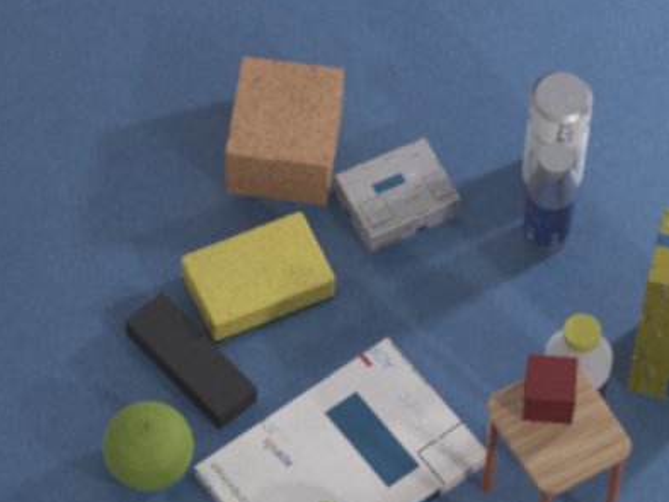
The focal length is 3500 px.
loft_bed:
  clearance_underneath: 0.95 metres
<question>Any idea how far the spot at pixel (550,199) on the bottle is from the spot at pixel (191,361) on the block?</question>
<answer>I get 0.34 metres.</answer>
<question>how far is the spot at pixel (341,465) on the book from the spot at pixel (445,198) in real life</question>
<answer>Roughly 0.27 metres.</answer>
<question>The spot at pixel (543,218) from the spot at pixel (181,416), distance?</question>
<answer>Somewhere around 0.36 metres.</answer>
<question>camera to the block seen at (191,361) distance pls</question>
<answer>Looks like 3 metres.</answer>
